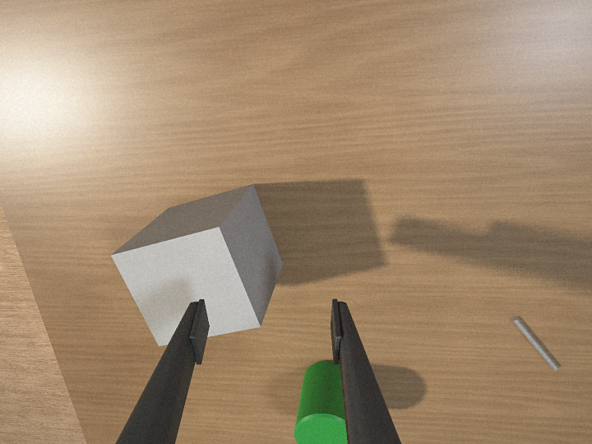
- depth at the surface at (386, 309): 0.212 m
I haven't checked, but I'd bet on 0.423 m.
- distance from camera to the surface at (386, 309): 0.212 m
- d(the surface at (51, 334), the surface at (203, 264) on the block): 0.161 m
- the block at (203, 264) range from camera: 0.155 m
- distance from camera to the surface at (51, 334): 0.252 m
